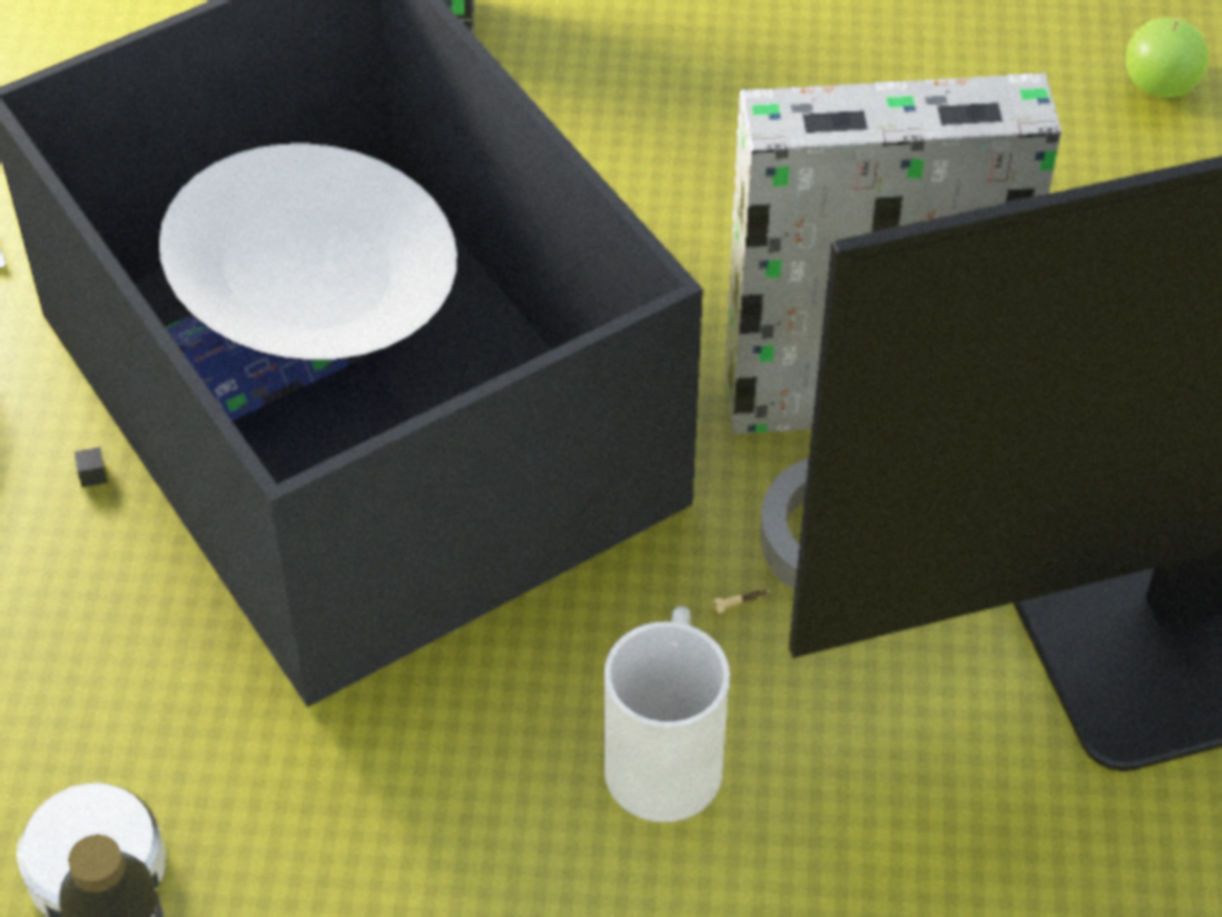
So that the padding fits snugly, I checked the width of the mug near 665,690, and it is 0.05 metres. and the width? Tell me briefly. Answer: Using the given value, 0.05 metres.
